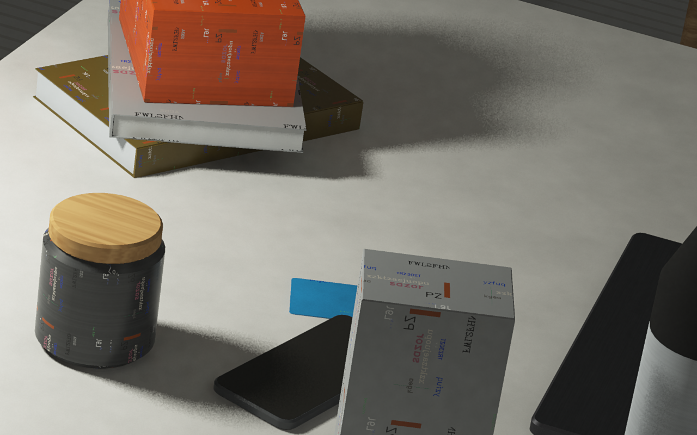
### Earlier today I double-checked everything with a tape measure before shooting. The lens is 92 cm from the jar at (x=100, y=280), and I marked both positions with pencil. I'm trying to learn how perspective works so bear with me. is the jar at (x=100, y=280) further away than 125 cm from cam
No

